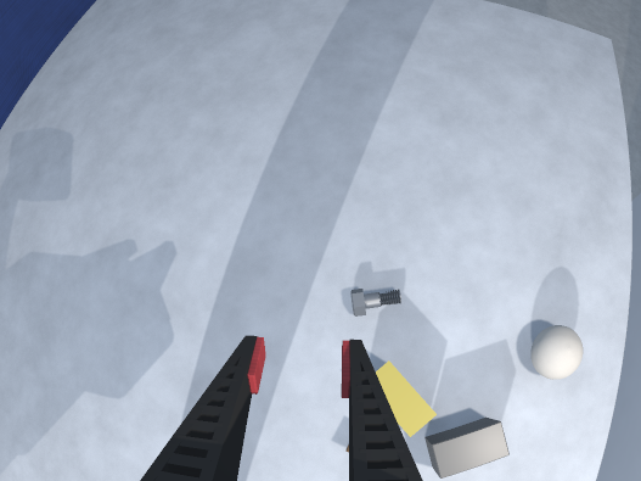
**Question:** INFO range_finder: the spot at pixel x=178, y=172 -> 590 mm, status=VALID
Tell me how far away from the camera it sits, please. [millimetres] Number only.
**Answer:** 590

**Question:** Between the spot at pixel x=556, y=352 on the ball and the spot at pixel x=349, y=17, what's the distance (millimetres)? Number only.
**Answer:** 654

